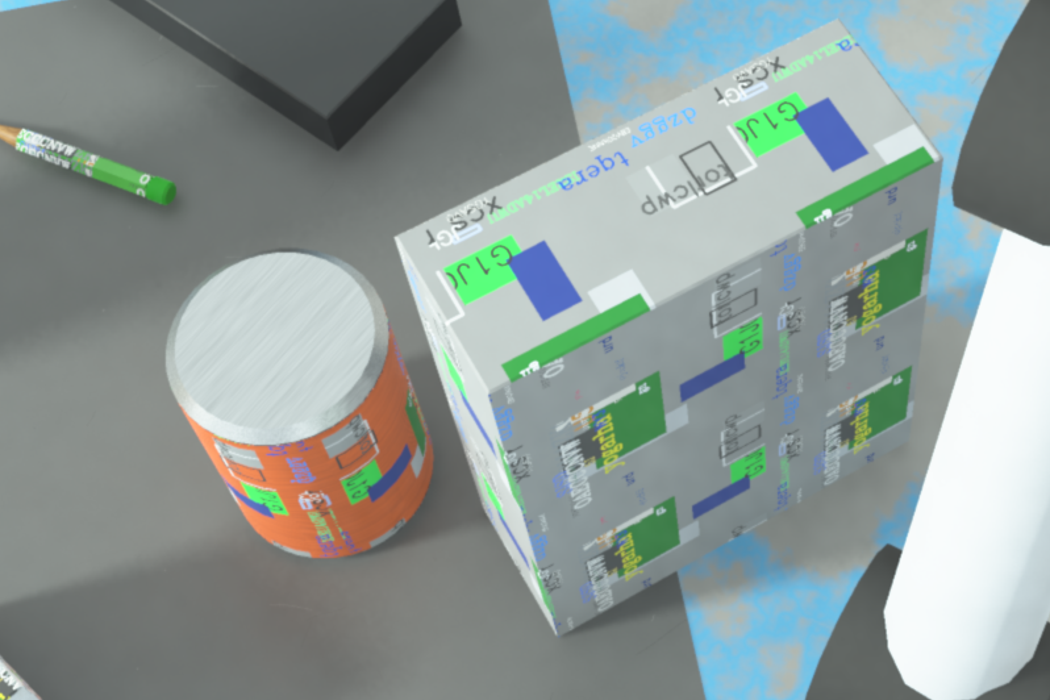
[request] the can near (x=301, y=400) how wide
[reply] about 7.1 cm
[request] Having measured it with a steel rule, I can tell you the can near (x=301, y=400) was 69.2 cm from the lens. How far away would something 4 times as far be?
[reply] 276.8 cm
